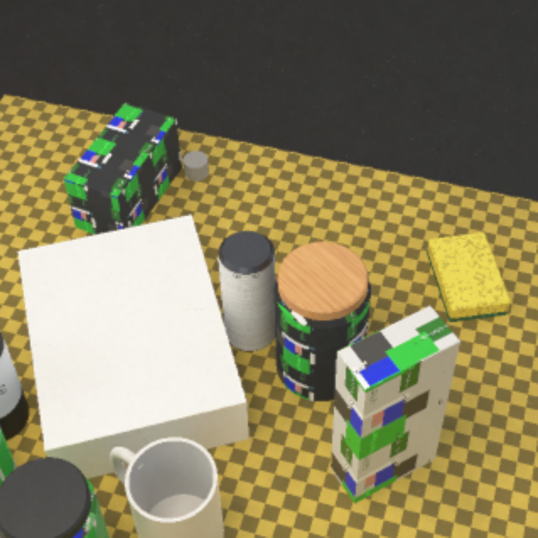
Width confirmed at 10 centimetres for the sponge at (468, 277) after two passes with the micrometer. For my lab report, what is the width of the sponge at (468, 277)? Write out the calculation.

Actual size: about 10.0 cm (your figure)
There's nothing to calculate: the width is 10.0 cm.
